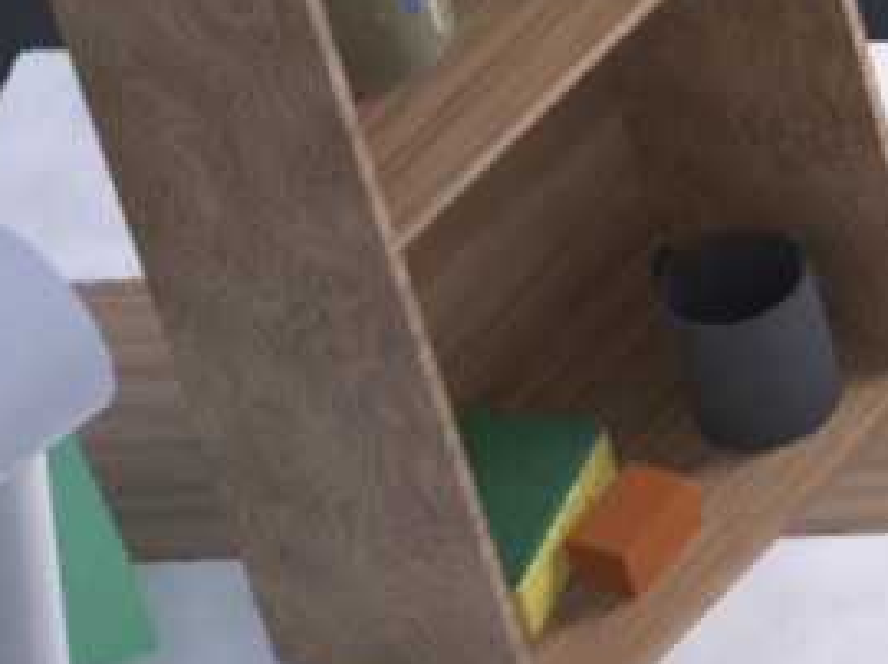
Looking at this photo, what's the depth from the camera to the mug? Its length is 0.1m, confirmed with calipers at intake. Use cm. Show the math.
Actual span = 10.0 cm (as stated)
Opposite edges: (719, 236), (779, 444)
Apparent span = √((779 - 719)² + (444 - 236)²) = 216 px
Focal length ≈ 8520 px
Distance = focal length · actual span / apparent span = 8520 · 10.0 / 216 = 394.4 cm
